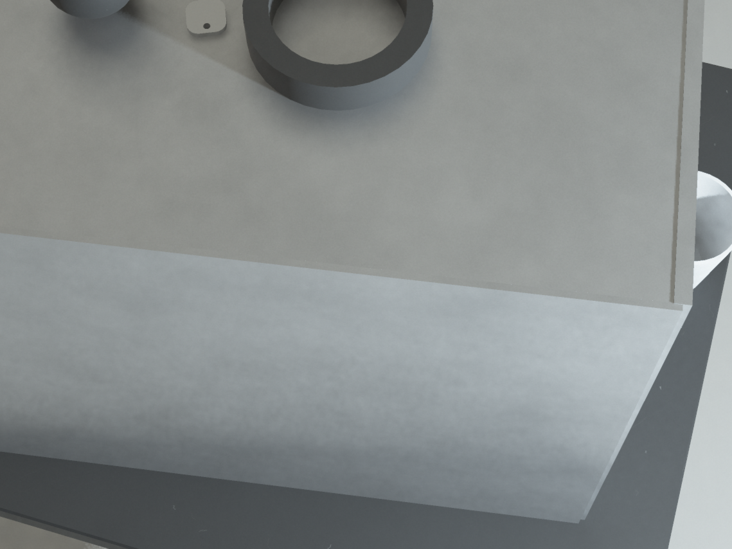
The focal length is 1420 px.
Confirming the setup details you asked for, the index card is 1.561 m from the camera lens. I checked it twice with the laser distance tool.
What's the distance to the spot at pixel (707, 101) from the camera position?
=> 1.275 m
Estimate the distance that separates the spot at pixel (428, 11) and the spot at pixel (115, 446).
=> 0.479 m
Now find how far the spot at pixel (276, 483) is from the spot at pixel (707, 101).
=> 0.518 m
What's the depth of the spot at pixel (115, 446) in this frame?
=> 1.092 m
